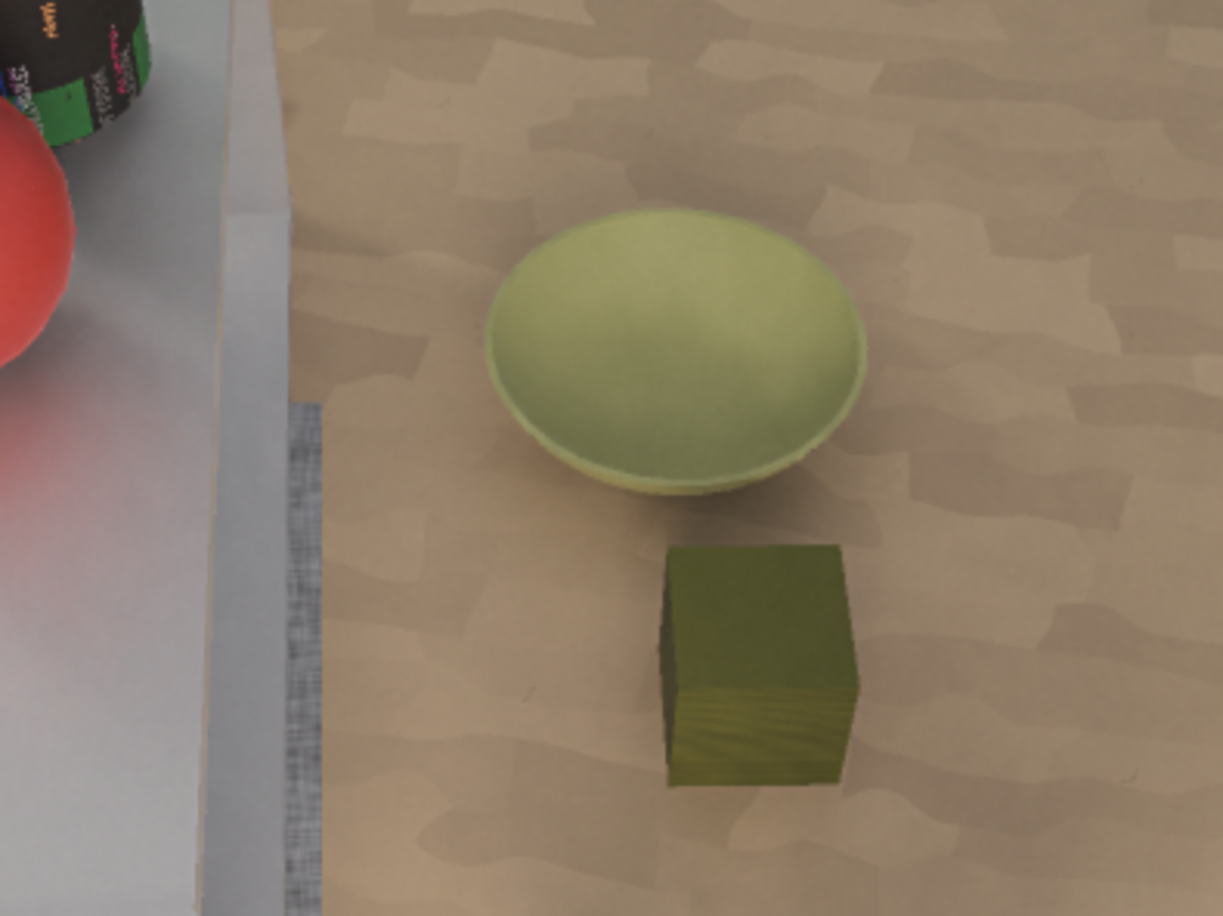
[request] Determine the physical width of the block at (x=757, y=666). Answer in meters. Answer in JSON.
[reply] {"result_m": 0.062}
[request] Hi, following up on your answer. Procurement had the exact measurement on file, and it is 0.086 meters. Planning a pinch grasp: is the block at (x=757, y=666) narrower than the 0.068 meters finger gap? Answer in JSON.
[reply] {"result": false}
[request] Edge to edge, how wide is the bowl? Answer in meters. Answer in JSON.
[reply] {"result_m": 0.196}
